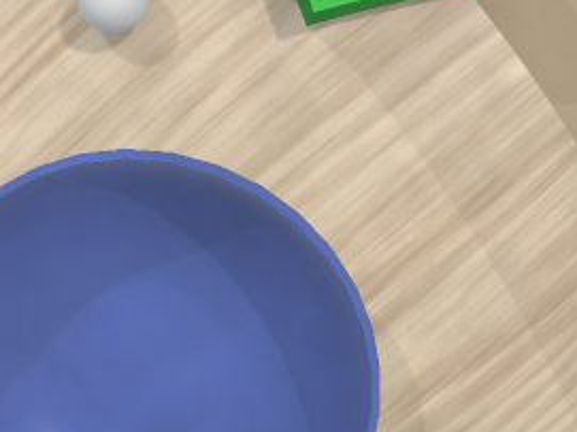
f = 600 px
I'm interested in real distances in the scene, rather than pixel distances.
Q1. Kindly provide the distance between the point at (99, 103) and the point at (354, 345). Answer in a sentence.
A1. Measured point to point, the point at (99, 103) and the point at (354, 345) are 0.132 metres apart.

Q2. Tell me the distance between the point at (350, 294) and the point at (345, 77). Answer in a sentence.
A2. The direct distance between the point at (350, 294) and the point at (345, 77) works out to 0.093 metres.

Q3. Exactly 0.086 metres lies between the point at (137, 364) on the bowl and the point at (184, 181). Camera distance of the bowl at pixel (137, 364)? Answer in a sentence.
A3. The camera is separated from the bowl at pixel (137, 364) by 0.239 metres.

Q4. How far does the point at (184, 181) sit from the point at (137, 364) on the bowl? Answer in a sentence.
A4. The distance from the point at (137, 364) on the bowl to the point at (184, 181) is 0.086 metres.

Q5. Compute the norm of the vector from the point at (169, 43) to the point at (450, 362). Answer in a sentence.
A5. Between the point at (169, 43) and the point at (450, 362), the distance is 0.182 metres.

